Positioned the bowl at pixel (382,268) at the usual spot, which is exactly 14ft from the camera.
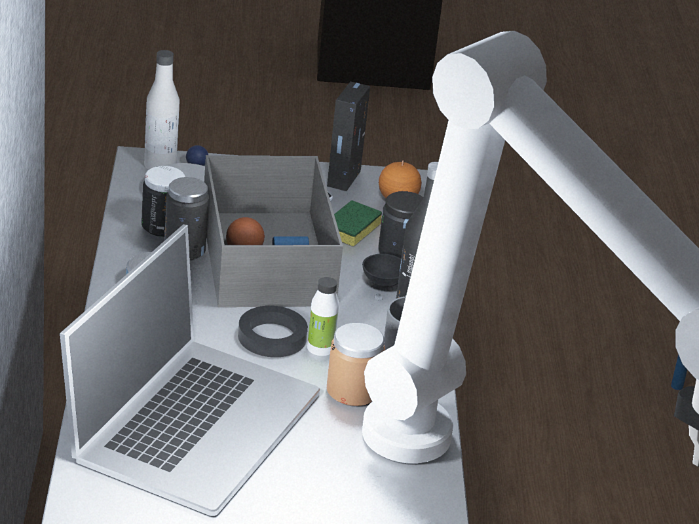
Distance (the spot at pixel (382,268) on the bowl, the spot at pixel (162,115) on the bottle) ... 2ft.
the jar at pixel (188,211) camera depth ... 14ft.
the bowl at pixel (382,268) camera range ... 14ft.
